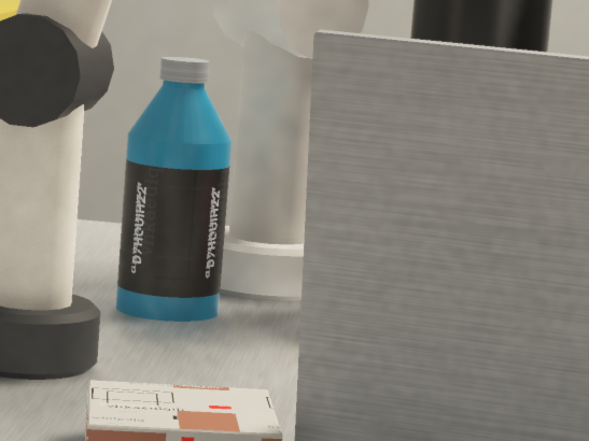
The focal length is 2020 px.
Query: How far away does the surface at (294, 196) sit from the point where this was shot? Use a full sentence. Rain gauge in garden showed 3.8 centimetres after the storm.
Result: The surface at (294, 196) sits 134.7 centimetres from the camera.
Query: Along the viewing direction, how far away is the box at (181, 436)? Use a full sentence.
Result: The distance from the camera to the box at (181, 436) is 90.2 centimetres.
